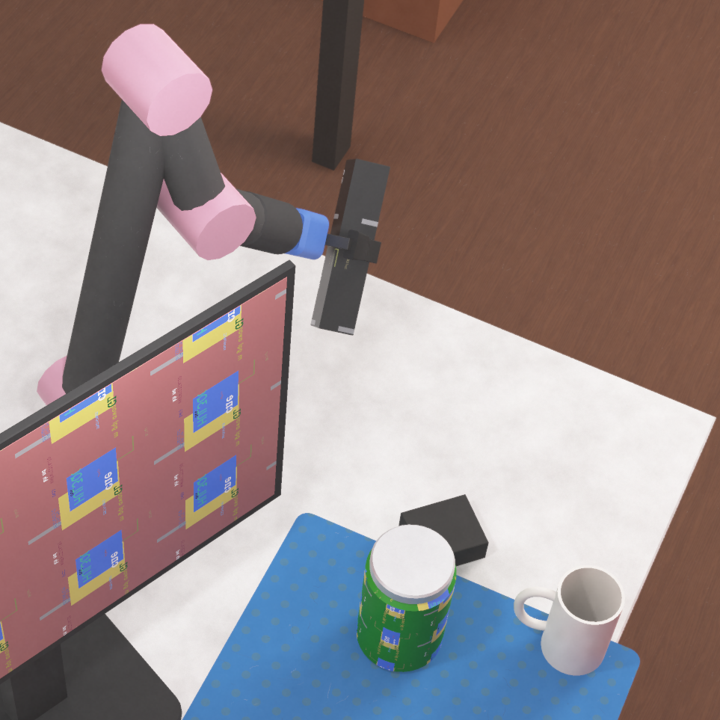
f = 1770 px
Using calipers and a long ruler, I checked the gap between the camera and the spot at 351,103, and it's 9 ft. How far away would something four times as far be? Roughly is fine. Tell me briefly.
That comes to 36 ft.
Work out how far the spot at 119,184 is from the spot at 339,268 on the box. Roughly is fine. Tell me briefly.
I get 1 ft.
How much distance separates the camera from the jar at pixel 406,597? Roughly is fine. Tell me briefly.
It's 5 ft away.
